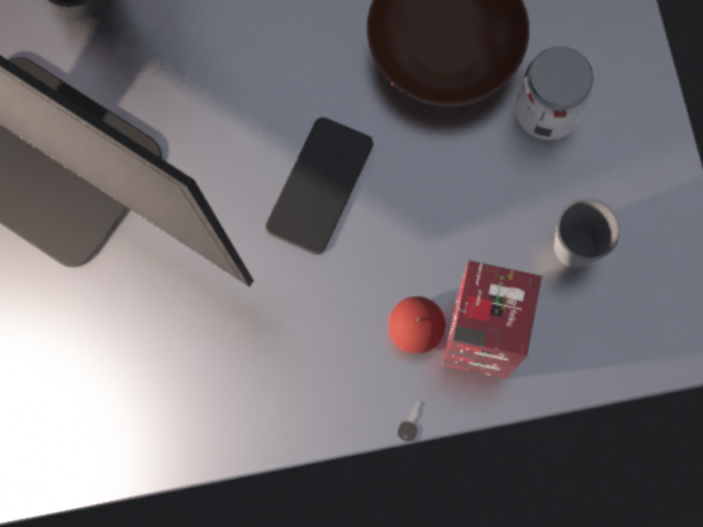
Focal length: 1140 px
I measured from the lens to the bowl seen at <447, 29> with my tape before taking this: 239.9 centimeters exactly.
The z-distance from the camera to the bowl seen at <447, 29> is 239.9 centimeters.
